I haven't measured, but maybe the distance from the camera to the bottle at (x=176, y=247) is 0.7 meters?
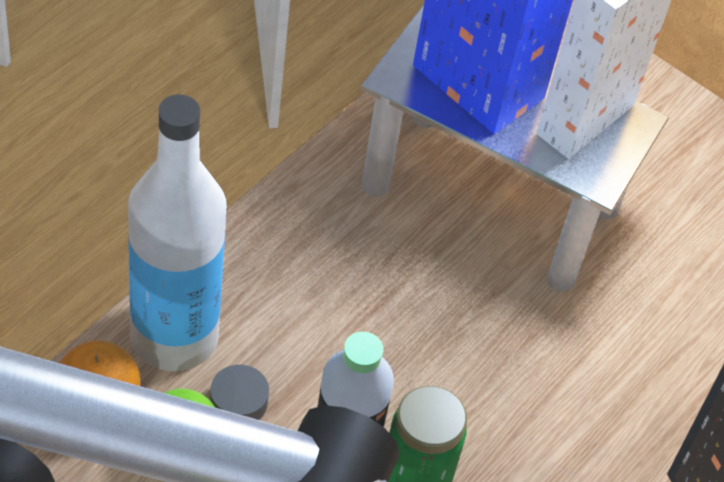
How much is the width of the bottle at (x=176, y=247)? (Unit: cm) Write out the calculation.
Depth ≈ 136.8 cm
Endpoints: (128, 233), (224, 233)
Apparent span = 224 - 128 = 96 px
Focal length ≈ 1750 px
True span = depth × apparent span / focal length = 136.8 × 96 / 1750 = 7.5 cm
